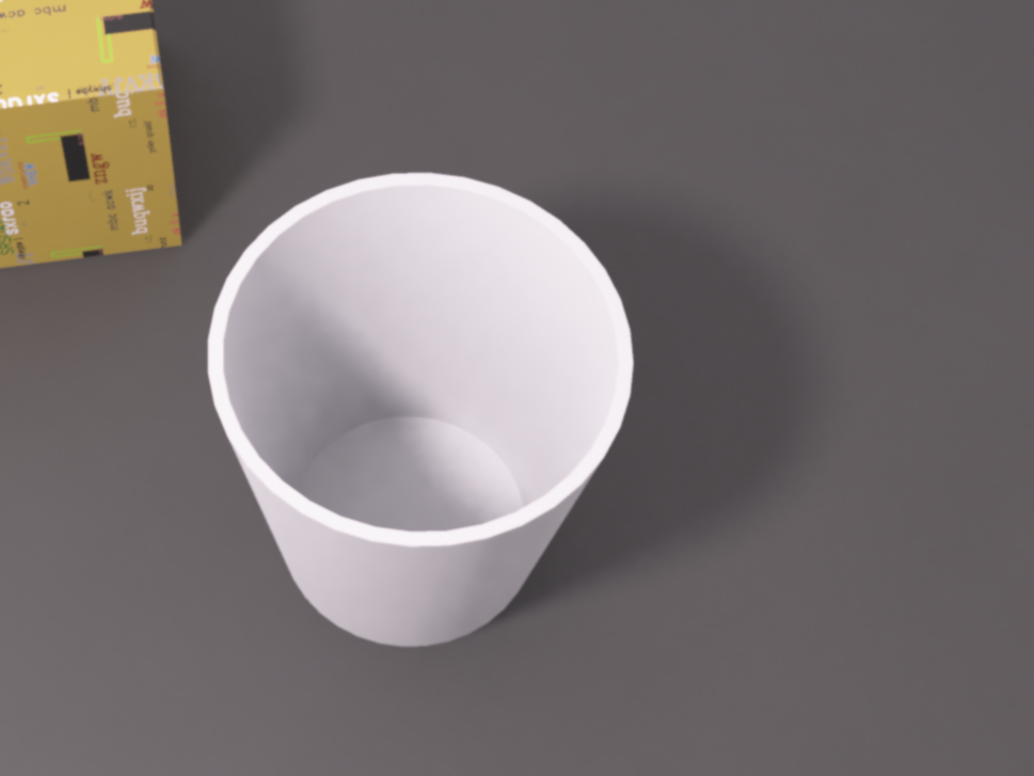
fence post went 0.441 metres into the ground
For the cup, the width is 0.087 metres.
